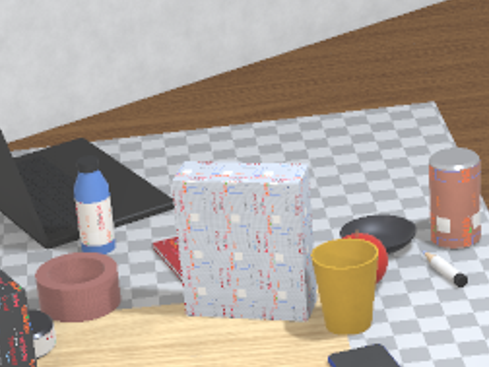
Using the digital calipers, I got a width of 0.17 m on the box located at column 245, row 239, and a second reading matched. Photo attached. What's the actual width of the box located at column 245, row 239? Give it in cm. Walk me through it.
Actual span = 17.0 cm (as stated)
There's nothing to calculate: the width is 17.0 cm.
